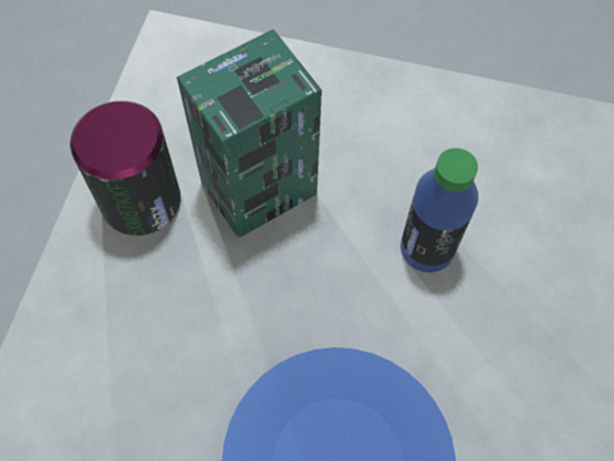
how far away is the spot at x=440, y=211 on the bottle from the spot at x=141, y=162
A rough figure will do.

0.23m

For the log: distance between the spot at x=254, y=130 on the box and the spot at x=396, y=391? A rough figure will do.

0.24m

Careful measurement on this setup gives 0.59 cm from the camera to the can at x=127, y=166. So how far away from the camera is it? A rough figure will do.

That 0.59 cm doesn't fit this picture. I'd estimate 0.59m.

